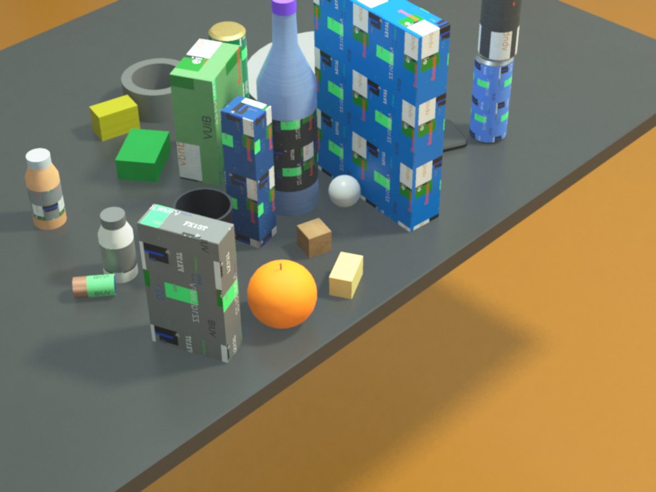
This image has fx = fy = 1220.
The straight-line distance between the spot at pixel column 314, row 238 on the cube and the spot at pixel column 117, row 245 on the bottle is 0.24 meters.
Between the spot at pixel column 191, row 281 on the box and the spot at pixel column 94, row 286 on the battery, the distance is 0.19 meters.
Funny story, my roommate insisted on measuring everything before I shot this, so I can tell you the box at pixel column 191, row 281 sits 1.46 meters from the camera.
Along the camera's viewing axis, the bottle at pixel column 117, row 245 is 1.61 meters out.
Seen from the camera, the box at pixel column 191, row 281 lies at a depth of 1.46 meters.
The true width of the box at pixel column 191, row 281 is 0.12 meters.
